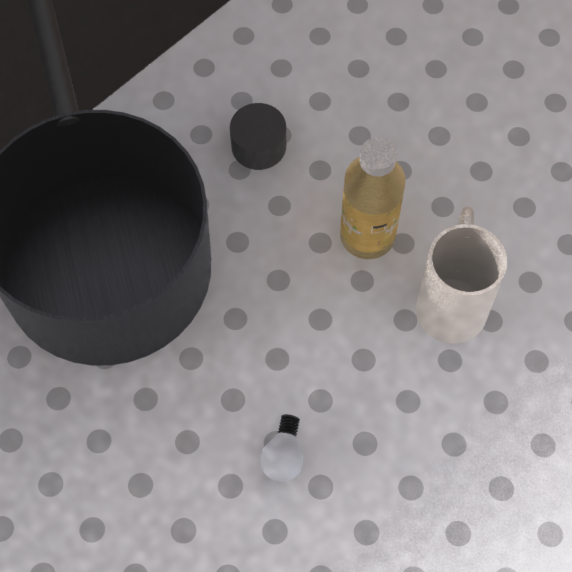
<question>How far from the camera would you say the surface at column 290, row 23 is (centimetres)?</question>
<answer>123.9</answer>
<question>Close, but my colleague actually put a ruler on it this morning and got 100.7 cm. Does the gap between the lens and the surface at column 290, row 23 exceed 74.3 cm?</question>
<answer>yep</answer>
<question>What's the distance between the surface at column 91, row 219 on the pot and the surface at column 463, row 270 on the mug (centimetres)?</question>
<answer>28.5</answer>
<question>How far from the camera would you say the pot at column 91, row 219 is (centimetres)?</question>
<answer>93.1</answer>
